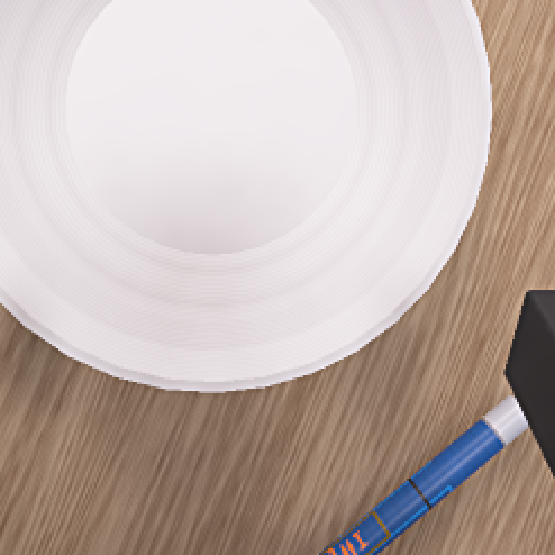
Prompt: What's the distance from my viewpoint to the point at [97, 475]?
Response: ~9 inches

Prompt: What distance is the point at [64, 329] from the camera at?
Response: ~7 inches

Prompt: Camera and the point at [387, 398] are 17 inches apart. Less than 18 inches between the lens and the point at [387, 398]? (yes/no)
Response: yes

